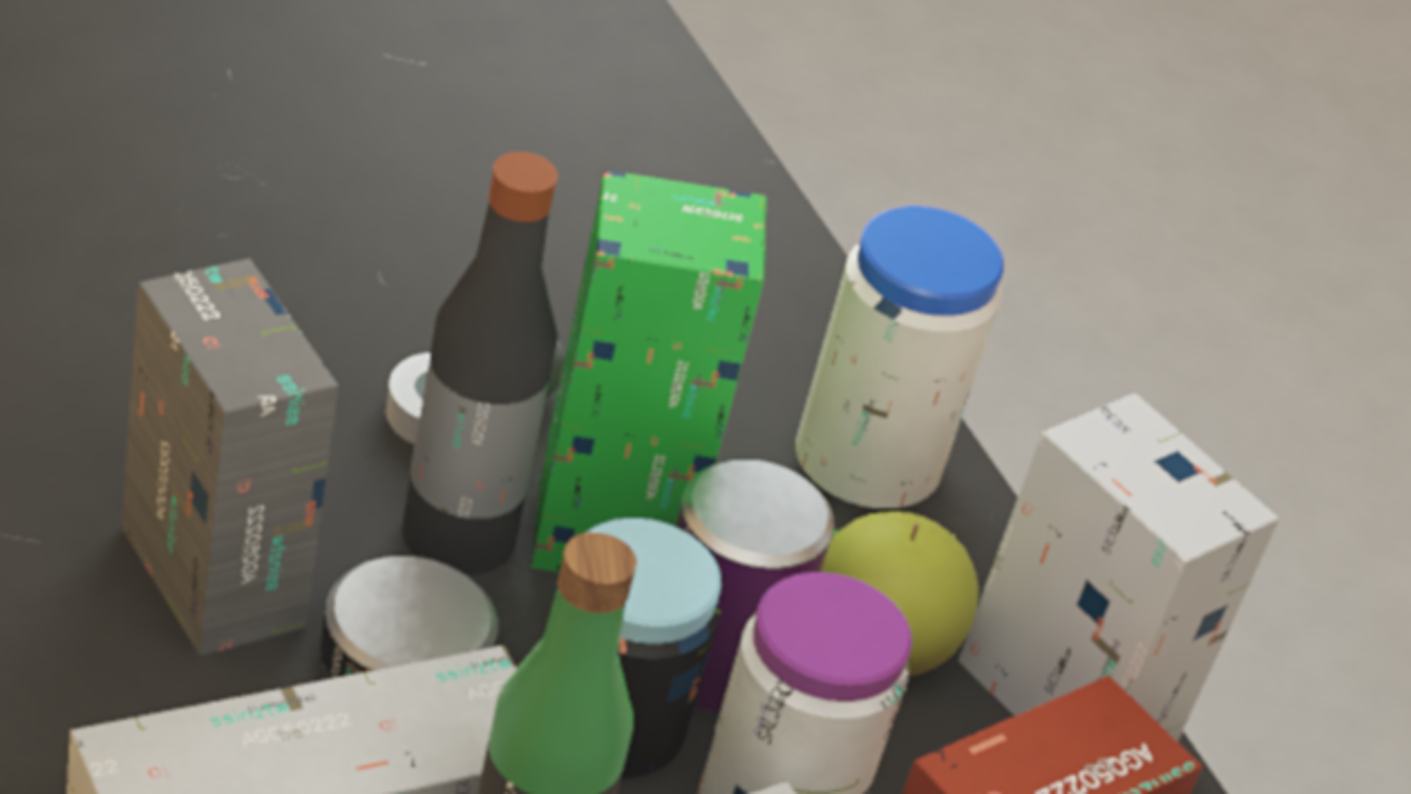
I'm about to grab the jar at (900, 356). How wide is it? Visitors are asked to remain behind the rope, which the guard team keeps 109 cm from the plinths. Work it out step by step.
Depth ~ 157.1 cm
Opposite edges: (828, 333), (971, 381)
Apparent size = sqrt((971 - 828)**2 + (381 - 333)**2) = 151 px
Focal length ~ 3040 px
True size = depth * apparent size / focal length = 157.1 * 151 / 3040 = 7.8 cm
